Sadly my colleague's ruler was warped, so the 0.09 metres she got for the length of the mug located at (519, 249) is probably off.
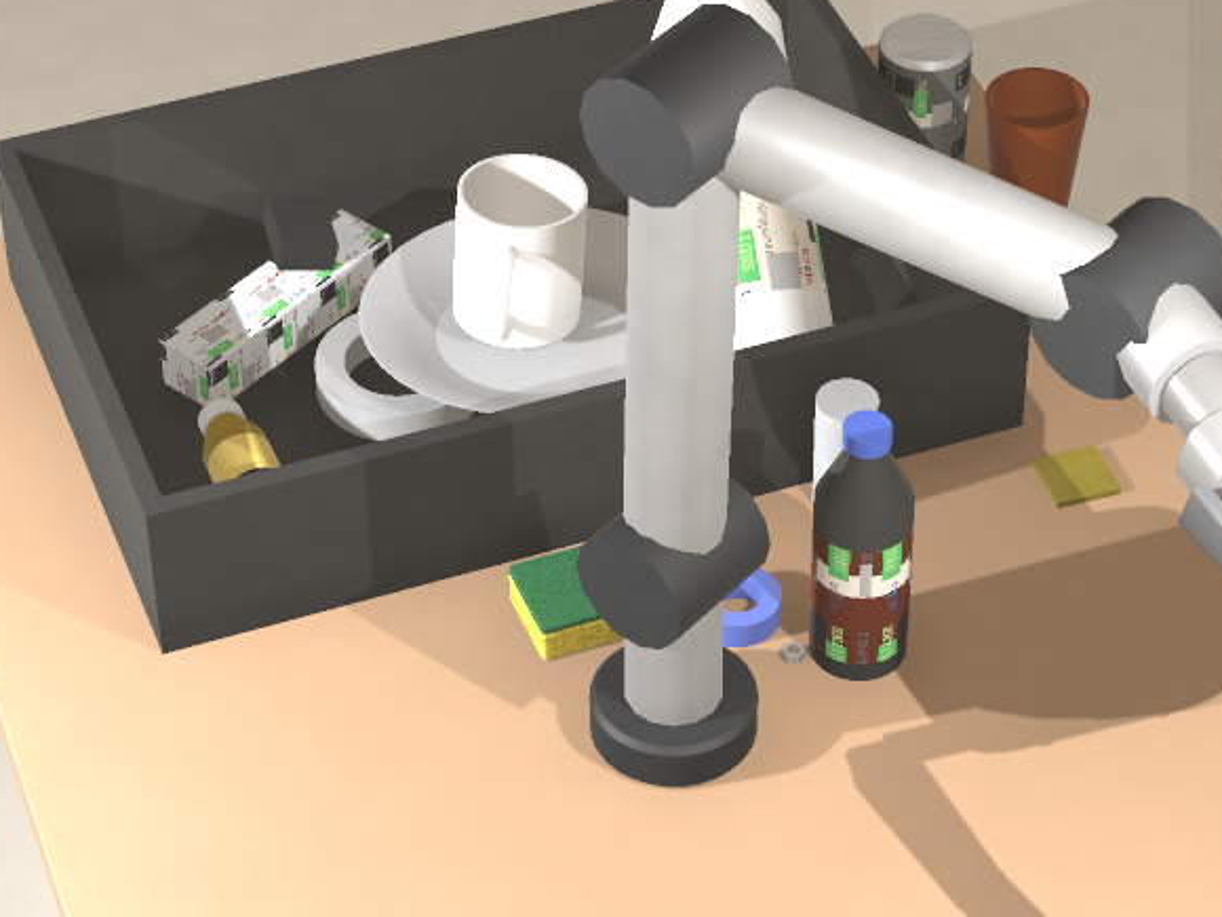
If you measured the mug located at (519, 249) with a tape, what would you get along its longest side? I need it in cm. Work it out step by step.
Depth ≈ 261.9 cm
Endpoints: (513, 347), (524, 155)
Size in pixels = sqrt((524 - 513)^2 + (347 - 155)^2) = 192 px
Focal length ≈ 3890 px
True size = depth * size in pixels / focal length = 261.9 * 192 / 3890 = 12.9 cm
